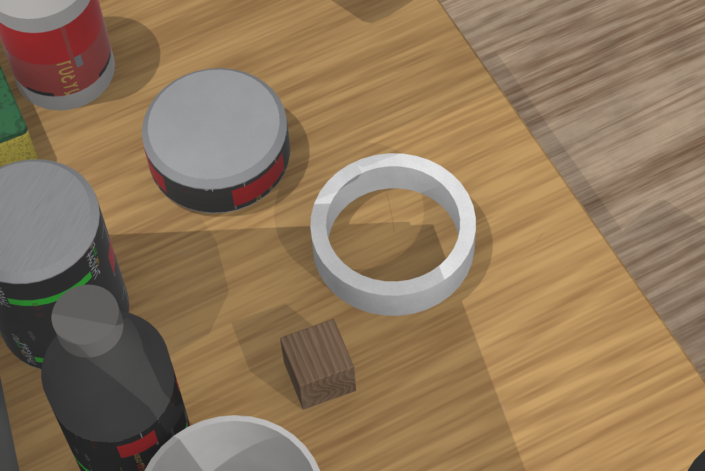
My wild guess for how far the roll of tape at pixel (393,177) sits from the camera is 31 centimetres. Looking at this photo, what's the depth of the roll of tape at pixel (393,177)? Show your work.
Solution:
True size ≈ 9.2 cm
Edge pixels: (311, 234), (475, 234)
Size in pixels = 475 - 311 = 164 px
Focal length ≈ 1620 px
Depth = focal length * true size / size in pixels = 1620 * 9.2 / 164 = 90.9 cm
